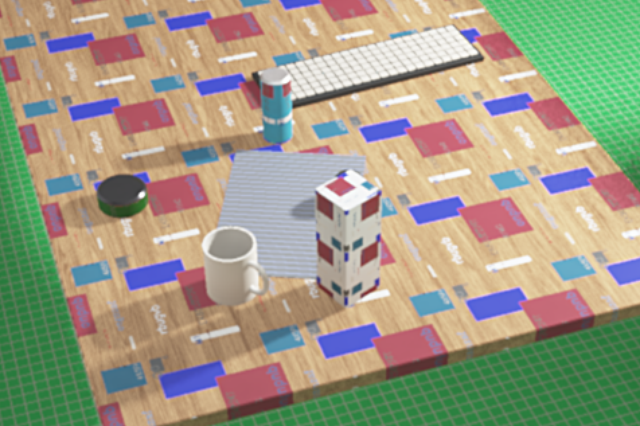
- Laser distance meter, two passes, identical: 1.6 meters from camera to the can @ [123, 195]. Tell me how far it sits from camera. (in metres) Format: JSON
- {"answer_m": 1.6}
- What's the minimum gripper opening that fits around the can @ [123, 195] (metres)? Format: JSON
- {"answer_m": 0.06}
